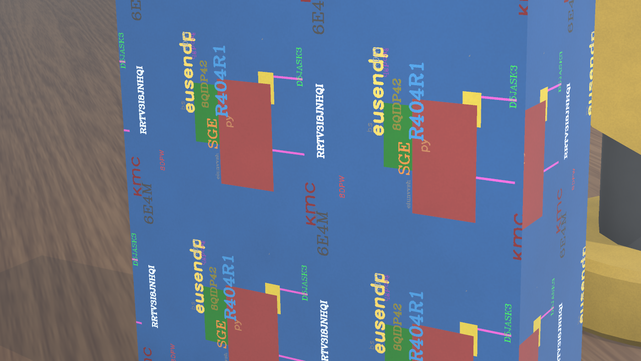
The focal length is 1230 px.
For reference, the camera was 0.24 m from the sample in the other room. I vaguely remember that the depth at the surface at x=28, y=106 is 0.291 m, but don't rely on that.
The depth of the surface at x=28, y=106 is 1.061 m.
